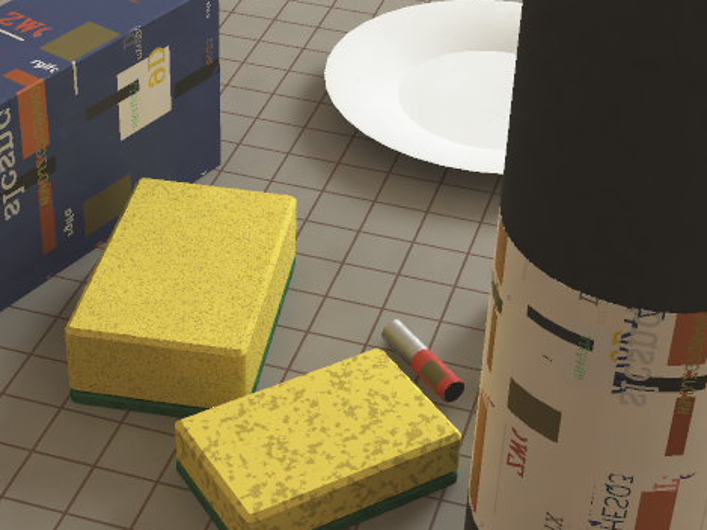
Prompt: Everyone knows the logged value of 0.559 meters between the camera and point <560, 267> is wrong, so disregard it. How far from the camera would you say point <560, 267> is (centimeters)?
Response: 43.3

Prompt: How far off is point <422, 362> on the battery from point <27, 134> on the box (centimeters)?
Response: 18.1

